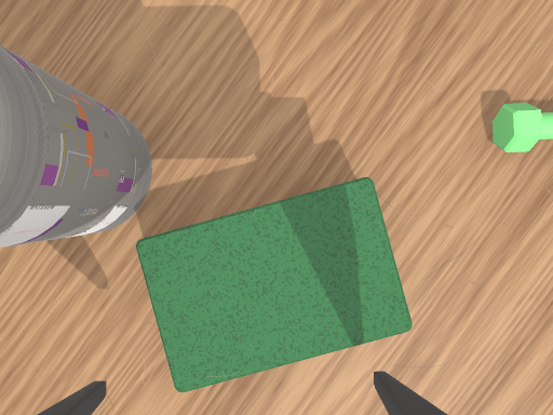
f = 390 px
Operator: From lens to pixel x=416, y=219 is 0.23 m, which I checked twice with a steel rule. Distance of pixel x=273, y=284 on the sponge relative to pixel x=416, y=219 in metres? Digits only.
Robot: 0.096
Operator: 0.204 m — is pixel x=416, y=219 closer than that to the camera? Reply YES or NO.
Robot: NO
